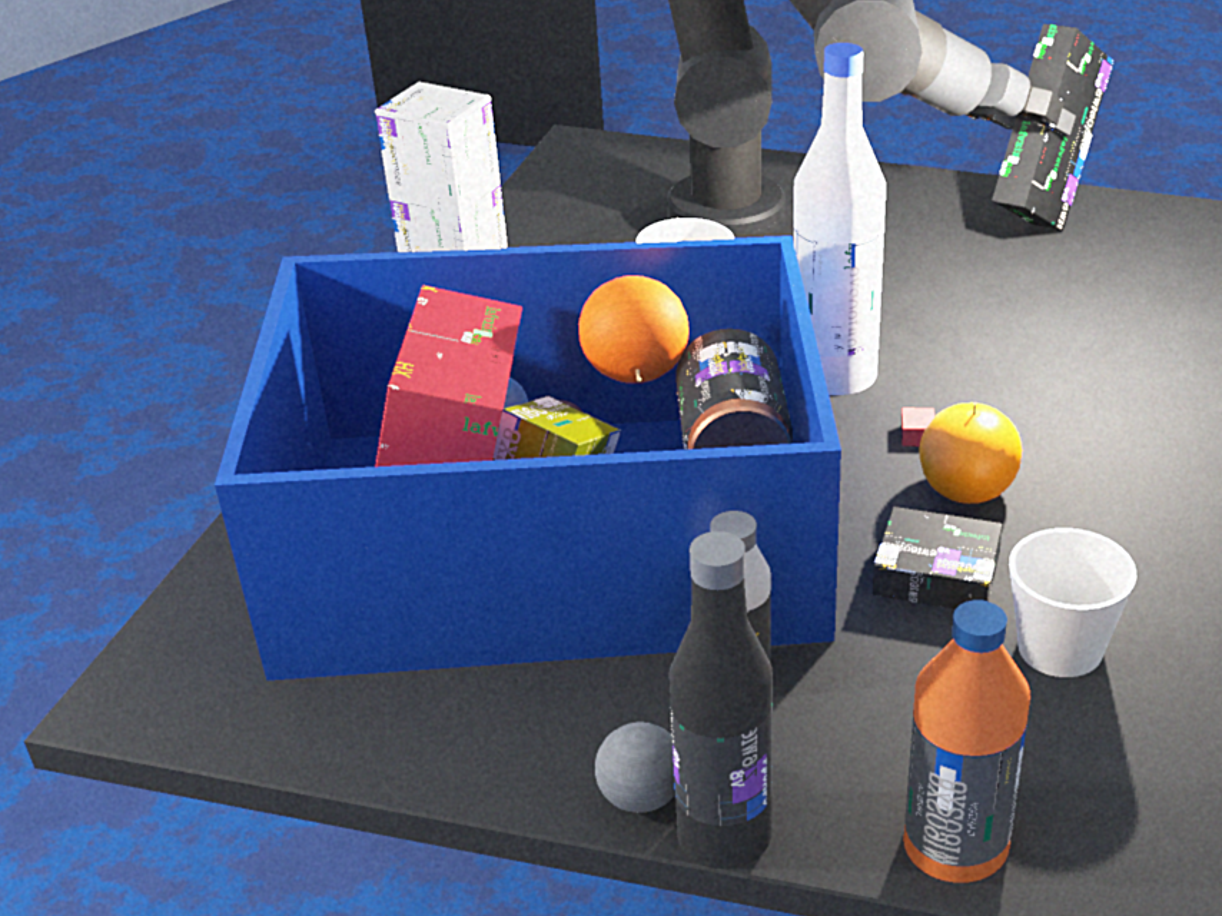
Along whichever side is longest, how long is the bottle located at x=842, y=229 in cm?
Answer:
roughly 30.6 centimeters
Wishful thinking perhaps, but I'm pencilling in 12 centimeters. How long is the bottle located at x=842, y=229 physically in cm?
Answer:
roughly 30.6 centimeters
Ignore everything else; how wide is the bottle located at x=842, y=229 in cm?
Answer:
roughly 7.4 centimeters
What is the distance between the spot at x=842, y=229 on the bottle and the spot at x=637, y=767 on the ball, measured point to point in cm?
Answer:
roughly 52.5 centimeters
